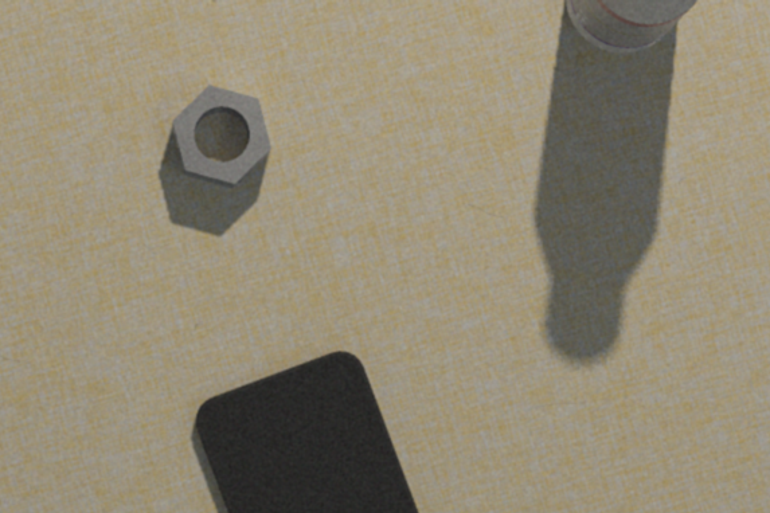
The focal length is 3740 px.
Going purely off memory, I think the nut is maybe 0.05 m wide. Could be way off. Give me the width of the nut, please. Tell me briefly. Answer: About 0.04 m.
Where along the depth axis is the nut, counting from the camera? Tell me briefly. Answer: Maybe 1.62 m.
